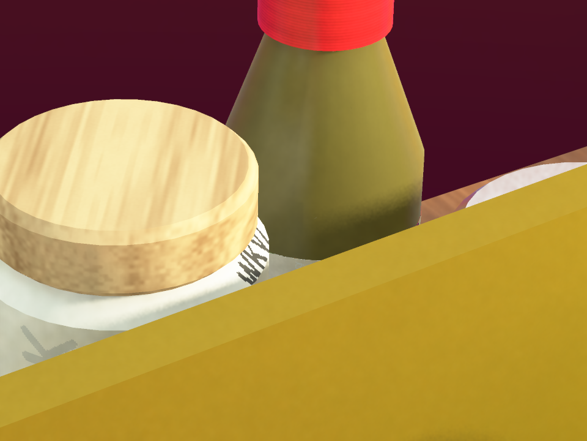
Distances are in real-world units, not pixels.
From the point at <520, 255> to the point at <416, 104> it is 201.1 centimetres.
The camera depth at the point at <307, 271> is 39.8 centimetres.
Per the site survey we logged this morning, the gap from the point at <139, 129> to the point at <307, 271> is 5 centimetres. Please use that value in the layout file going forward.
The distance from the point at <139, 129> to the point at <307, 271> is 5 centimetres.
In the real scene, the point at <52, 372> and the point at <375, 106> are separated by 11.3 centimetres, point to point.
